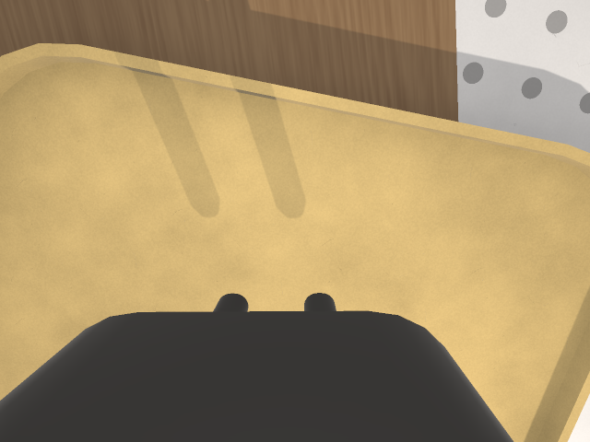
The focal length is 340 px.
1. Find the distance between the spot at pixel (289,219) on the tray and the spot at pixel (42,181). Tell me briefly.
Close to 10.7 cm.
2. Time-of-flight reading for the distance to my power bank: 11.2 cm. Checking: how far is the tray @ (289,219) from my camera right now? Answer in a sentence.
The tray @ (289,219) sits about 14.5 cm away.
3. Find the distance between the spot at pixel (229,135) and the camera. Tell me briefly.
Estimated at 13.8 cm.
